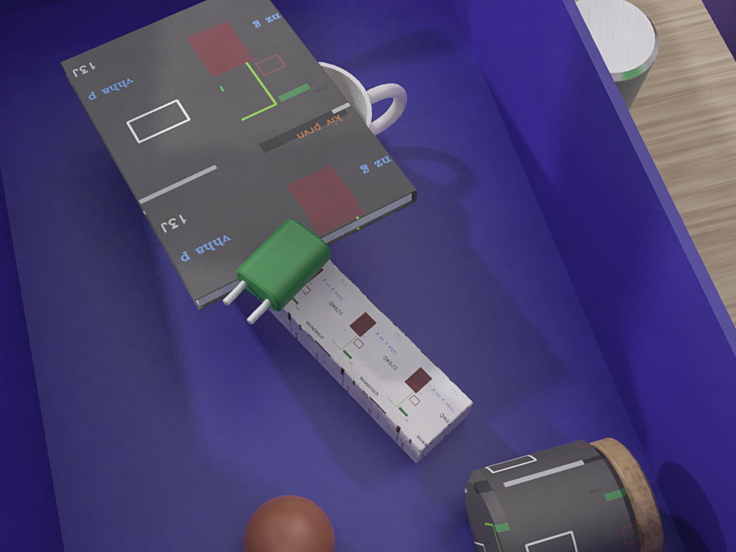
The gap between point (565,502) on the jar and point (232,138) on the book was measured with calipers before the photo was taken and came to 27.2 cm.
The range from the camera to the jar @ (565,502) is 48.8 cm.
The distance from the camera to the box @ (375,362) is 56.2 cm.
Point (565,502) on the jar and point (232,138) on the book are 27.2 cm apart.
